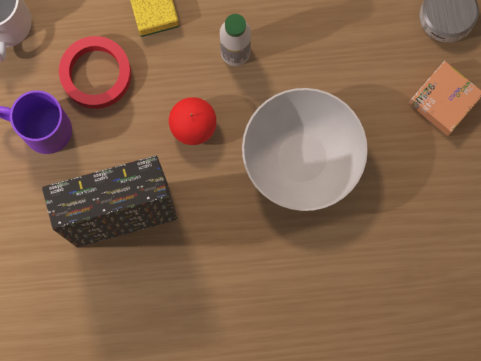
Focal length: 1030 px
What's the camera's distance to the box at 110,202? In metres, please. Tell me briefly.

The box at 110,202 sits about 1.34 m away.

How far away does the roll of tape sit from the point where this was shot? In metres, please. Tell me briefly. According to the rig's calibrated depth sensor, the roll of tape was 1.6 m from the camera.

That's 1.6 m.

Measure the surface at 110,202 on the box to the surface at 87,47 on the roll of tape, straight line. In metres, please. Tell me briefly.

Straight line: 0.34 m.

